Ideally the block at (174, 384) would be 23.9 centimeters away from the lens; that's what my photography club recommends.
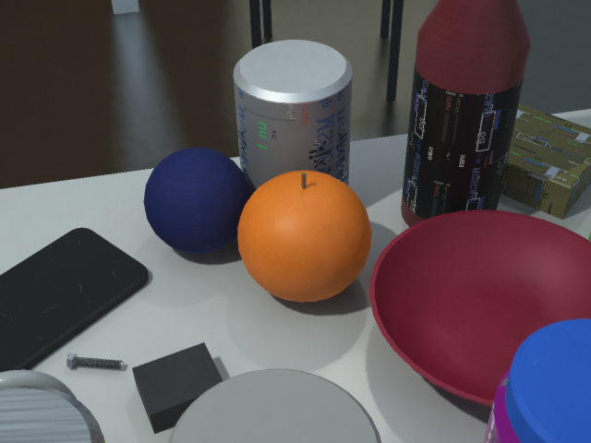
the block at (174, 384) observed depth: 40.6 centimeters
